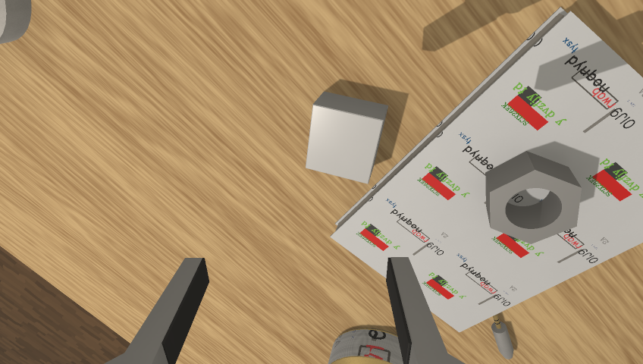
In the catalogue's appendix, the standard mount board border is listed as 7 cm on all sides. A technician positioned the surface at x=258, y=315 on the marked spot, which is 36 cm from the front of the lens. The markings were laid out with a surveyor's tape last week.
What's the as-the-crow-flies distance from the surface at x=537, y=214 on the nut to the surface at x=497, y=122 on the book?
Straight line: 5.6 cm.
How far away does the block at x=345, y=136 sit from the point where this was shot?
Depth: 20.4 cm.
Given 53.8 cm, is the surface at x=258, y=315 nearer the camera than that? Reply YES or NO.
YES.
